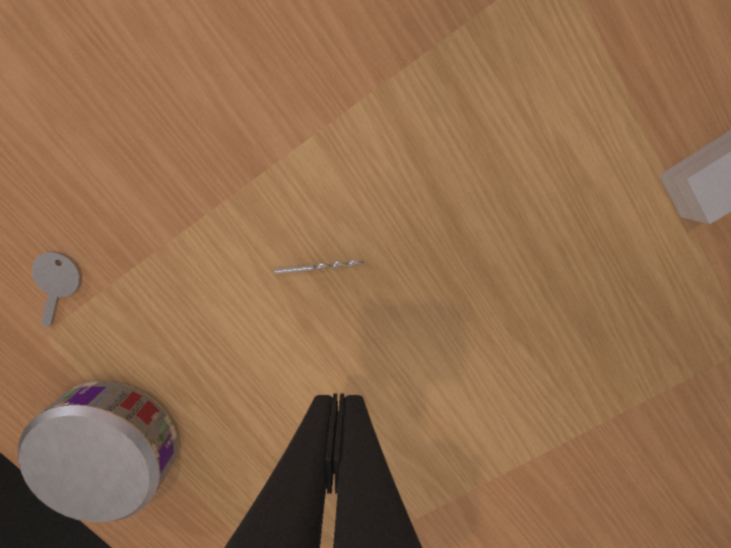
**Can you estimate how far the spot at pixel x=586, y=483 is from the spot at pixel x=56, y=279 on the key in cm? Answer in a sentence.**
Between the spot at pixel x=56, y=279 on the key and the spot at pixel x=586, y=483, the distance is 36.4 cm.

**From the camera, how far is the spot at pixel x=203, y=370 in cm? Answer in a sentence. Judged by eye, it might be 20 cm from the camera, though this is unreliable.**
The range from the camera to the spot at pixel x=203, y=370 is 28.1 cm.

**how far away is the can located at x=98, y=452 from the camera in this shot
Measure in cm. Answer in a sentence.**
The z-distance from the camera to the can located at x=98, y=452 is 25.9 cm.

